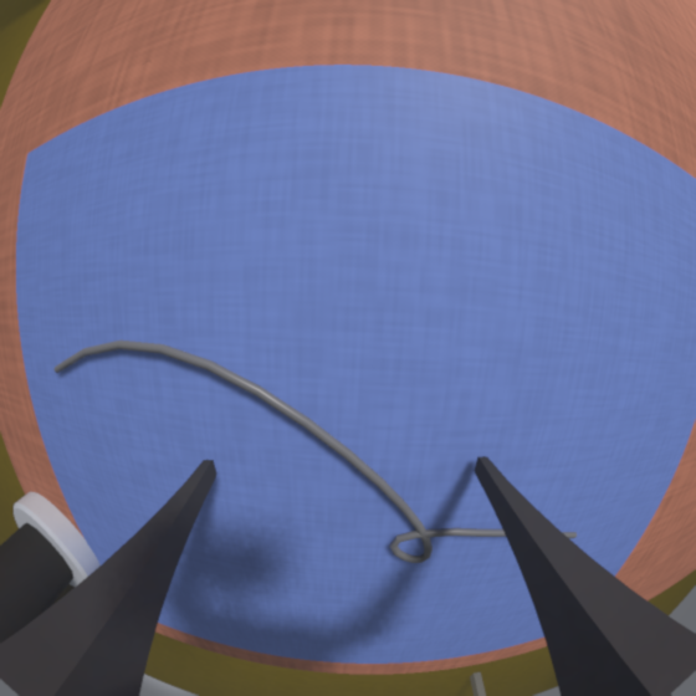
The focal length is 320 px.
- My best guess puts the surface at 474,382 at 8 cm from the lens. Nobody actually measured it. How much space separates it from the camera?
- approximately 10.4 cm
